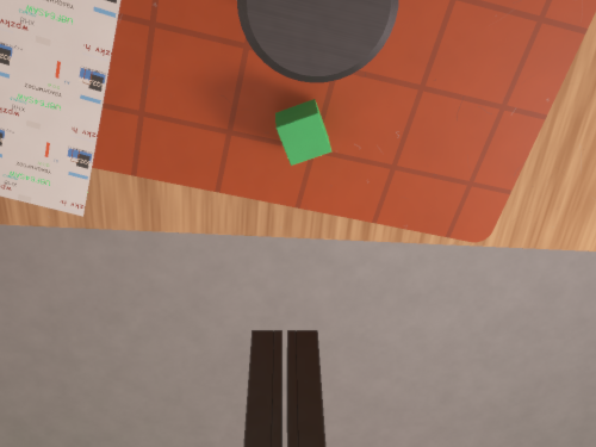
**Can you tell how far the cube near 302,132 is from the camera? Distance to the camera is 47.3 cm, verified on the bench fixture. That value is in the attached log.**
47.3 cm.

